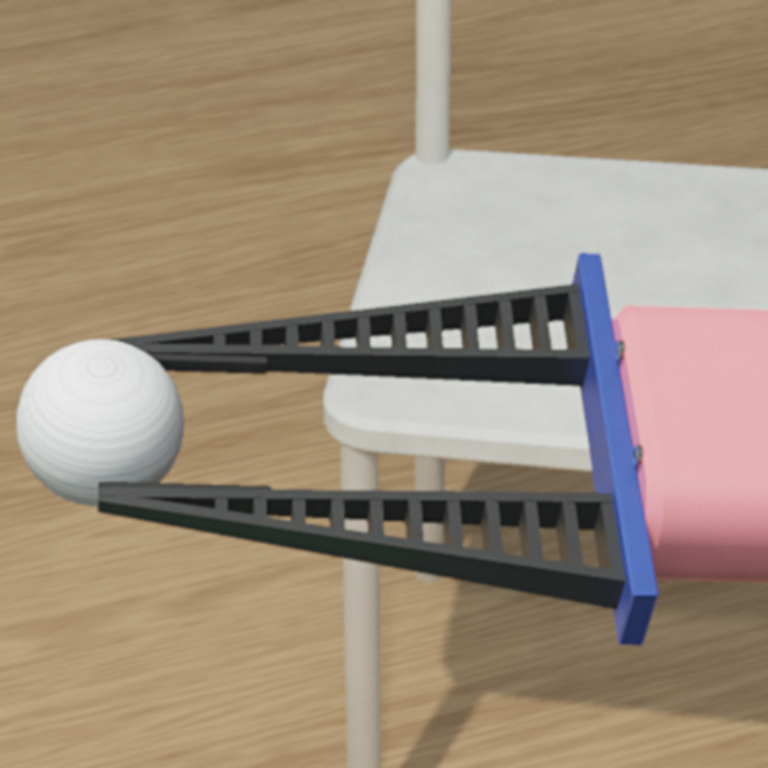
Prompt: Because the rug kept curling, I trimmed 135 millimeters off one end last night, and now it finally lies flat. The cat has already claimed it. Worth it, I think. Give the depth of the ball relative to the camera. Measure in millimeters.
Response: 535 millimeters

